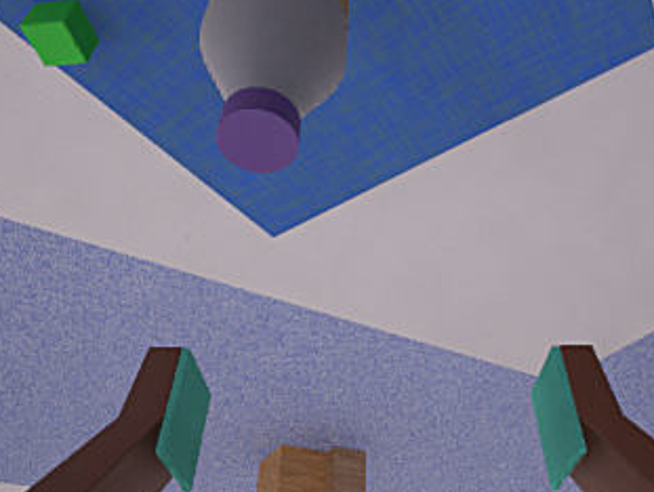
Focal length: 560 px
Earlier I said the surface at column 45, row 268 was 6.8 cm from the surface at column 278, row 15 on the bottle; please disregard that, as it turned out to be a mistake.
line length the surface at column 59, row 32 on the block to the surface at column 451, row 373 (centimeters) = 242
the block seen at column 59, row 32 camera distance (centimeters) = 36.6
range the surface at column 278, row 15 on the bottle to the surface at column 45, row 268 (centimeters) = 206.6
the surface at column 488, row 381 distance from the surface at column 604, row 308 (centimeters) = 210.7
